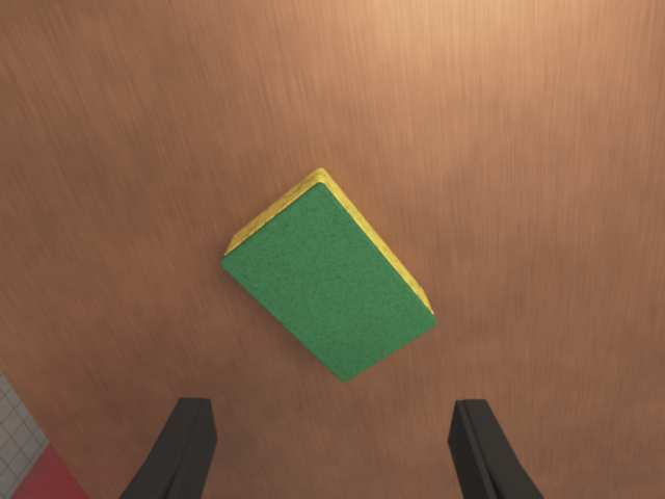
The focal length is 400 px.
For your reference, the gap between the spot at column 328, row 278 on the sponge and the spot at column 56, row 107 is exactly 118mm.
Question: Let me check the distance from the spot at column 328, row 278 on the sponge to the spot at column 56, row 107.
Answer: 118mm.

